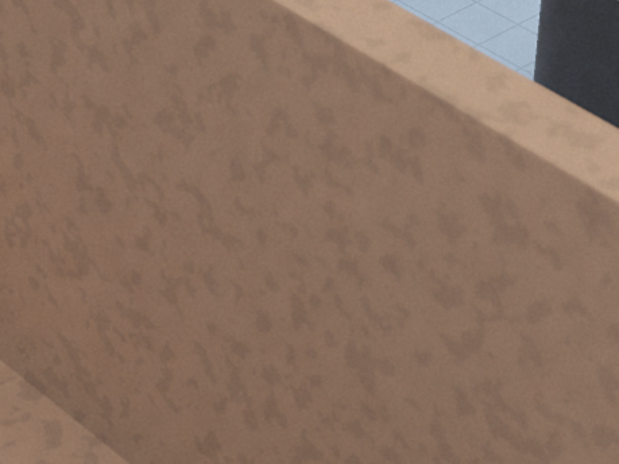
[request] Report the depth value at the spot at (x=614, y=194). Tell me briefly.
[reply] Somewhere near 19.8 centimetres.
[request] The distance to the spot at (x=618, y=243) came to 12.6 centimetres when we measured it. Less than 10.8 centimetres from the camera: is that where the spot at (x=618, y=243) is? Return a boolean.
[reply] false
